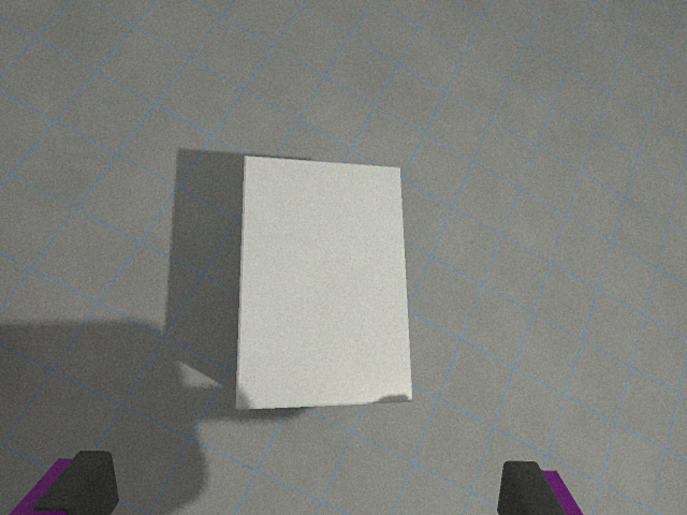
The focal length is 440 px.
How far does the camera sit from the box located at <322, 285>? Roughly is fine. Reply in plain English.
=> About 16cm from the camera.
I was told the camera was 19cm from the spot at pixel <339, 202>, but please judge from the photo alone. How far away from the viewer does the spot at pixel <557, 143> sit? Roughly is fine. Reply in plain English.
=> Approximately 29cm.
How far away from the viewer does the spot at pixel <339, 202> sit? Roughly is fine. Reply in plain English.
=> Maybe 17cm.
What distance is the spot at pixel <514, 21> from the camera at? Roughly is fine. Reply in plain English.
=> The spot at pixel <514, 21> sits about 31cm away.
